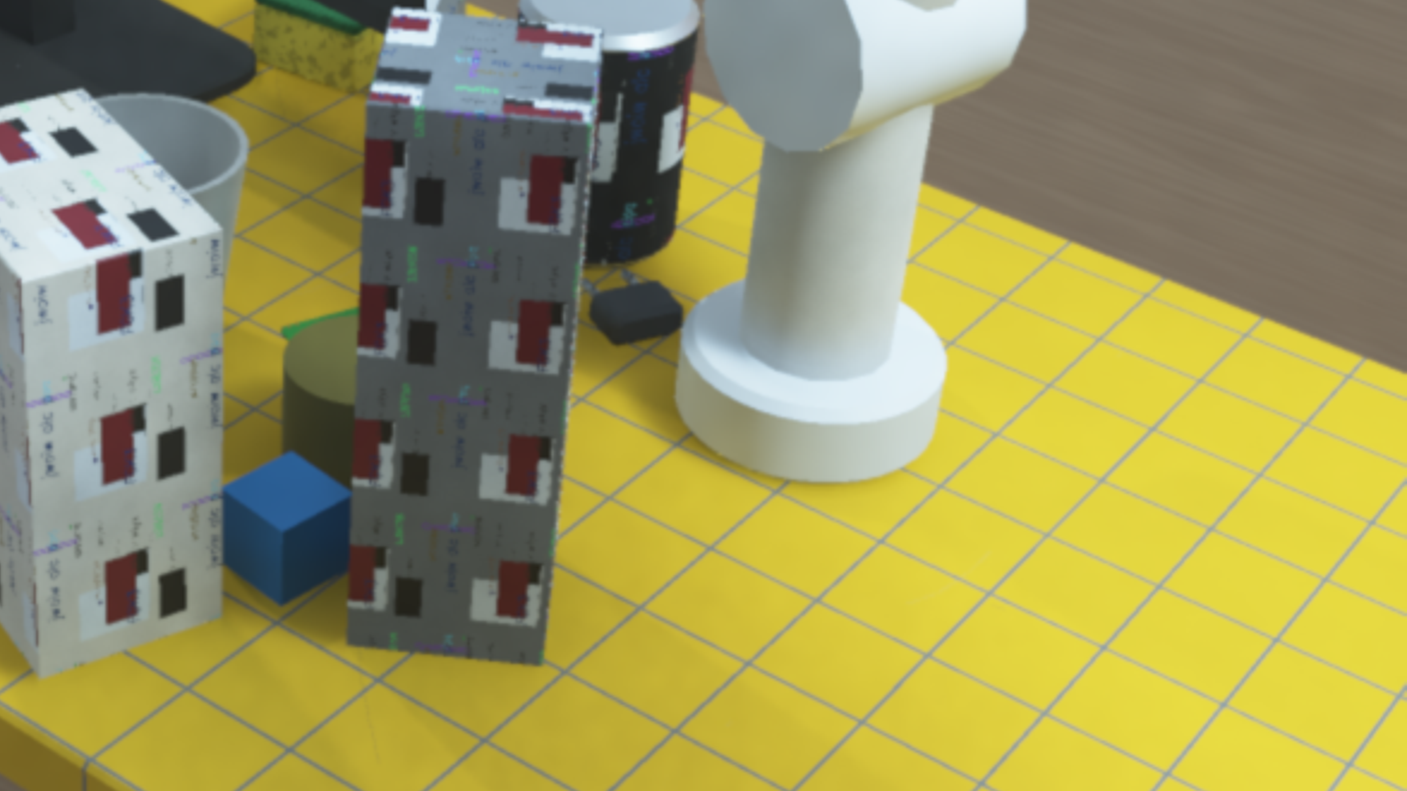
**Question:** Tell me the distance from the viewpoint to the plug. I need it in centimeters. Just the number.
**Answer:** 104.3

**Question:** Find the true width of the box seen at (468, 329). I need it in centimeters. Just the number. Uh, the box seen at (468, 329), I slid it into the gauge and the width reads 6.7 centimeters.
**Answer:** 6.7

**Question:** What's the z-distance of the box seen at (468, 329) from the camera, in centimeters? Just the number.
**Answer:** 80.6

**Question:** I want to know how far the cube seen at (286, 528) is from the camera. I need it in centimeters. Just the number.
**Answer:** 88

